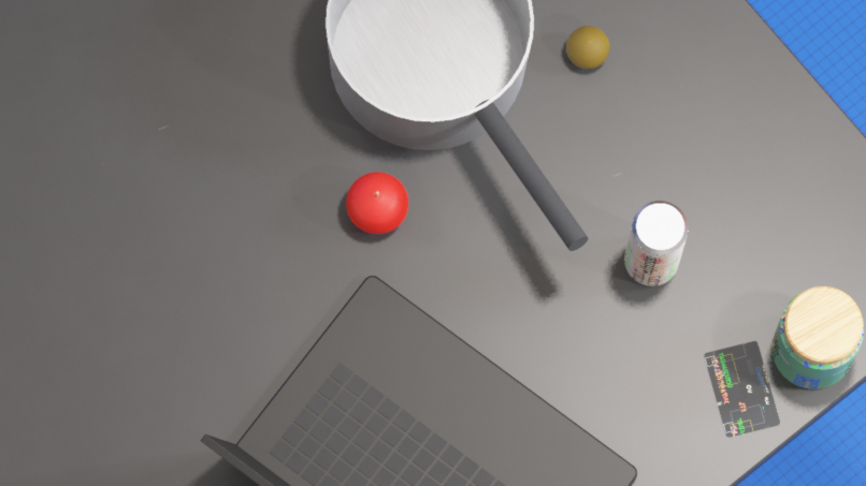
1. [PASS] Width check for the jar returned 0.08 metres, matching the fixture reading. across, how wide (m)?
0.08 metres
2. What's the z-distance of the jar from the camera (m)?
4.55 metres
